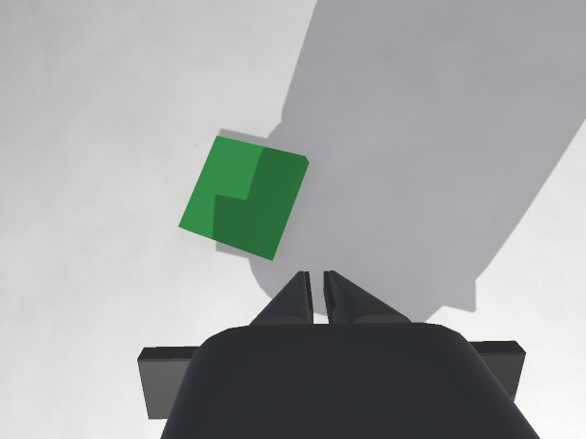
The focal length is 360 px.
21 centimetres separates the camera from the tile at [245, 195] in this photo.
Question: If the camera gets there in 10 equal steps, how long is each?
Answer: It works out to 2.1 centimetres.

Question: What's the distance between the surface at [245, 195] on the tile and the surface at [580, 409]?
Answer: It comes to 18.3 centimetres.

